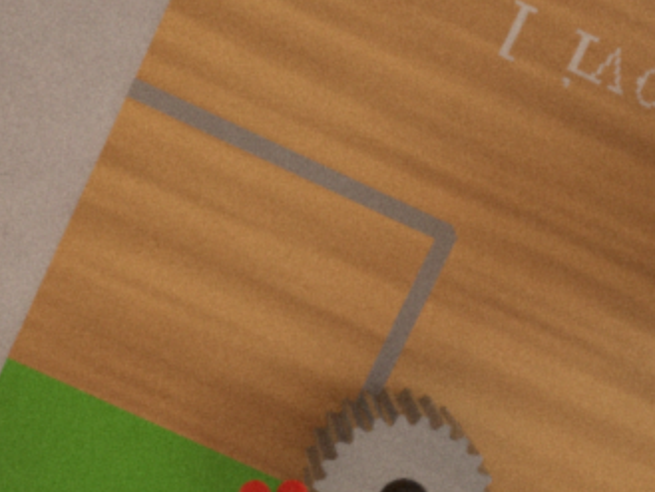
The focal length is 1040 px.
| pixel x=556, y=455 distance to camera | 18.9 centimeters |
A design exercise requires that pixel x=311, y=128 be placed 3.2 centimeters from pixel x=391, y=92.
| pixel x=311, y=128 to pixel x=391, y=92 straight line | 1.5 centimeters |
